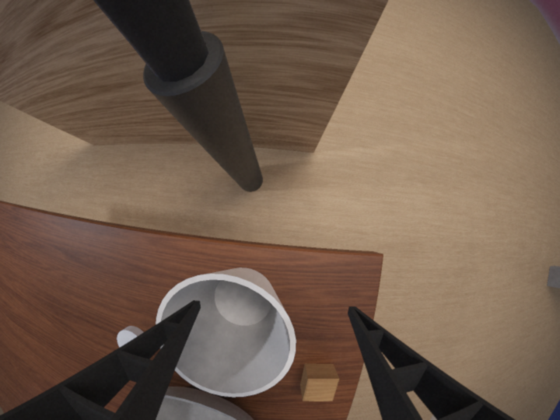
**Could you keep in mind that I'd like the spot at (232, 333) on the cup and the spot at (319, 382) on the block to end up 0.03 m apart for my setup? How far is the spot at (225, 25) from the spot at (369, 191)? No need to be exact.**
0.75 m

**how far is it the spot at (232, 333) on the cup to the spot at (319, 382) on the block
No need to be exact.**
0.09 m

